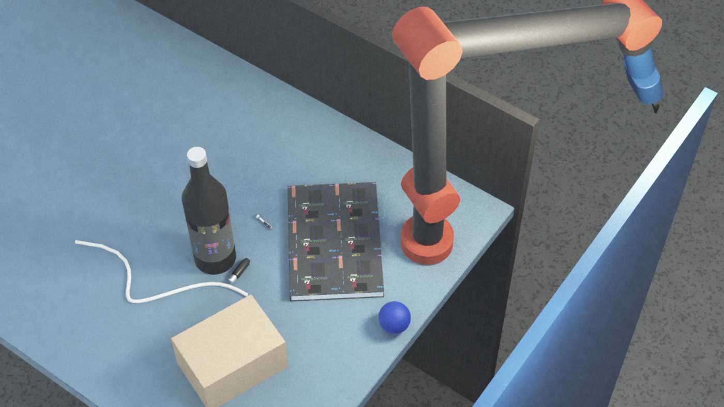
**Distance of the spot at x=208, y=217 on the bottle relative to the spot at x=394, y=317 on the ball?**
1.2 feet

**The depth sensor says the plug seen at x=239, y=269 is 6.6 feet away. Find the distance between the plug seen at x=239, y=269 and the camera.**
6.6 feet

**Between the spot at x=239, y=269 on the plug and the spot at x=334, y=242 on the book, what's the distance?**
0.5 feet

